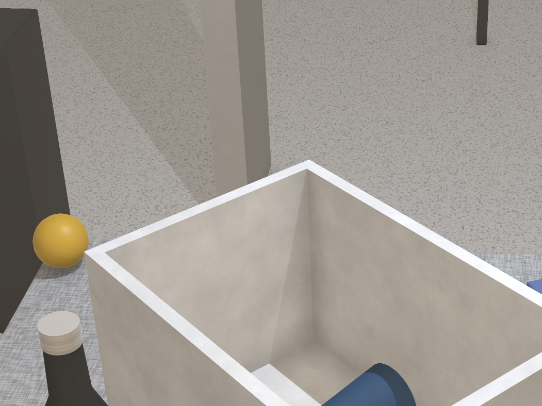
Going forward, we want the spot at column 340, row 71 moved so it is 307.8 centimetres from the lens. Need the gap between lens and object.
355.9 centimetres

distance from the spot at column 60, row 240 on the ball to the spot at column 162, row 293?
31.6 centimetres

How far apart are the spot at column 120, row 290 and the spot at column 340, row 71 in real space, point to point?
259.2 centimetres

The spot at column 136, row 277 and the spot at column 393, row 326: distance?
25.6 centimetres

